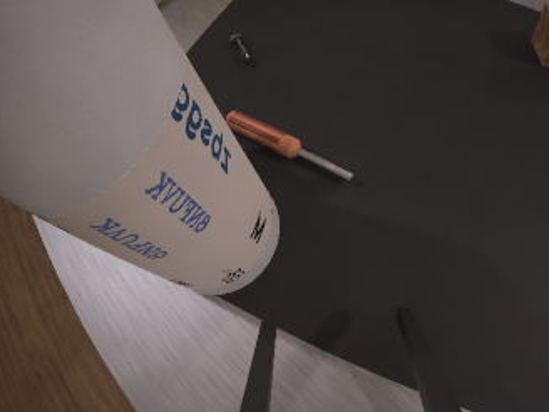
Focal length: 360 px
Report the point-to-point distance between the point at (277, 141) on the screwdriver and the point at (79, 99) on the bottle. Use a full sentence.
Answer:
Going straight from the point at (277, 141) on the screwdriver to the point at (79, 99) on the bottle covers 13.4 centimetres.
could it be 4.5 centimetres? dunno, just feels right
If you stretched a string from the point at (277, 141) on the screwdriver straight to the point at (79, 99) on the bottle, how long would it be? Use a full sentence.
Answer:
Measured point to point, the point at (277, 141) on the screwdriver and the point at (79, 99) on the bottle are 13.4 centimetres apart.
